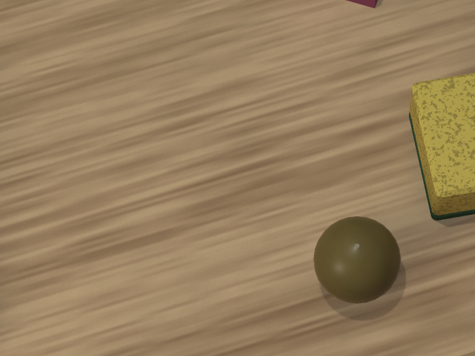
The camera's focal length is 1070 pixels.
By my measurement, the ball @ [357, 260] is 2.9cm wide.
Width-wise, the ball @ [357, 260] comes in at 2.9cm.
